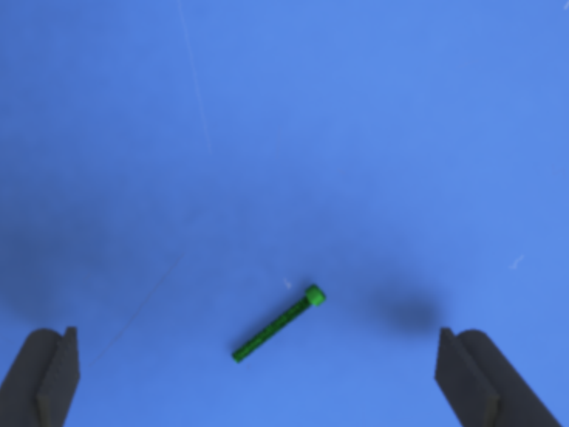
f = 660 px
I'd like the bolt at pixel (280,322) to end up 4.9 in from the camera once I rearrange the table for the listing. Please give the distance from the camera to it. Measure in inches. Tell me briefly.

5.8 in from the camera.

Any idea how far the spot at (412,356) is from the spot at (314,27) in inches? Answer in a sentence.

I get 3.1 in.

